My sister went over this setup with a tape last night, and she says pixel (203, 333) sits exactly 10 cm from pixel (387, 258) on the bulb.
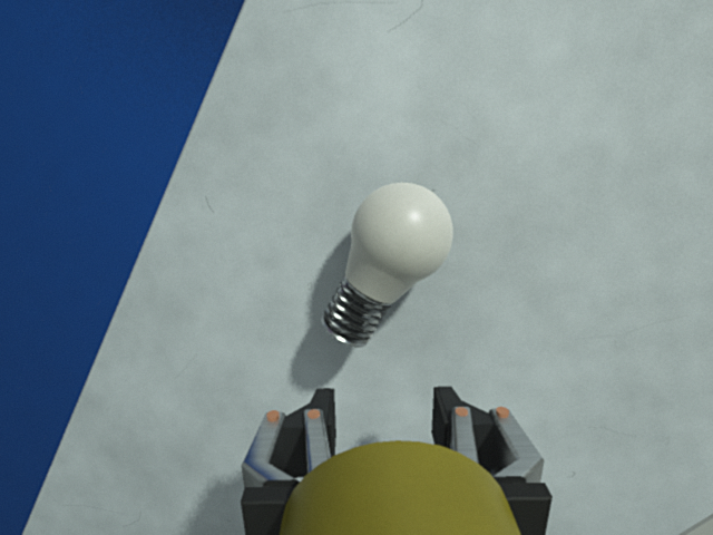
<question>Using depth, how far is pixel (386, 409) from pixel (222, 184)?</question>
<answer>As the crow flies, pixel (386, 409) to pixel (222, 184) is 11.4 cm.</answer>
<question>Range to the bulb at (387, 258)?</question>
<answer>In camera coordinates, the bulb at (387, 258) has a depth of 12.1 cm.</answer>
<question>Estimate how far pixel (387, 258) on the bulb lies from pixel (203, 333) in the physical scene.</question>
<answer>In the real scene, pixel (387, 258) on the bulb and pixel (203, 333) are separated by 10 cm, point to point.</answer>
